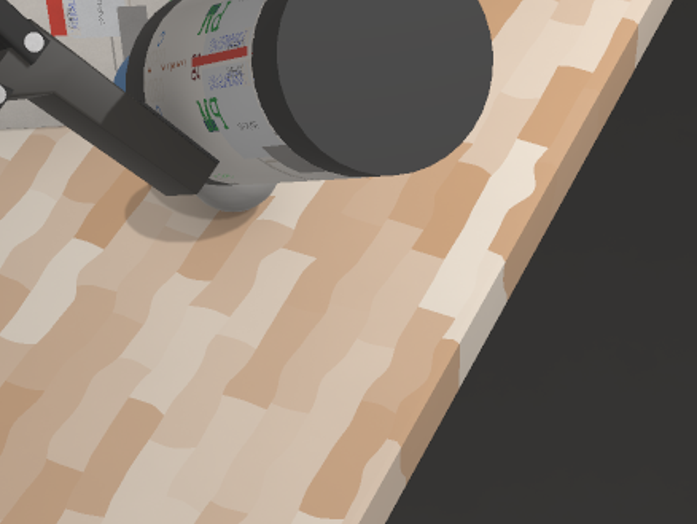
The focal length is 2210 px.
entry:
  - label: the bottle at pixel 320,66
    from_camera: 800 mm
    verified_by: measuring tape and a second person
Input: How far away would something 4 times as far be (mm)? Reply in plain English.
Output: Going by the figure you gave, it's 3200 mm.
